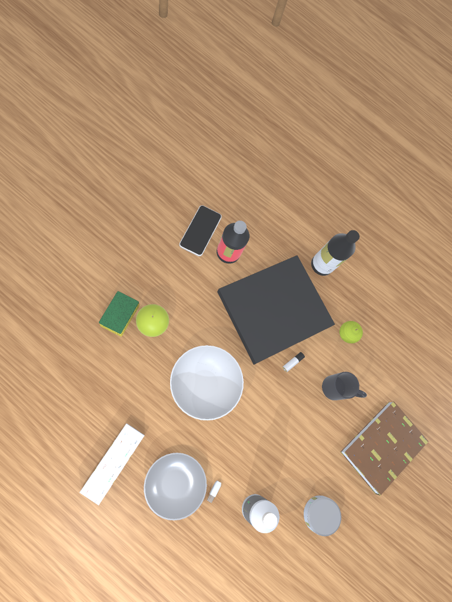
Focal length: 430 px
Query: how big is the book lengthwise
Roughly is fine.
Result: 20 cm.
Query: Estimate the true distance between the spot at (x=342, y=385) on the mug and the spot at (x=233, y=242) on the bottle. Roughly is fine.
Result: 48 cm.
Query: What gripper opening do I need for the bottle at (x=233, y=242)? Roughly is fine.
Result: 6 cm.
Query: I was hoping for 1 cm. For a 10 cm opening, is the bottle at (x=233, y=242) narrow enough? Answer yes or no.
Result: Yes.
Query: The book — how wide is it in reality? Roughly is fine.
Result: 14 cm.
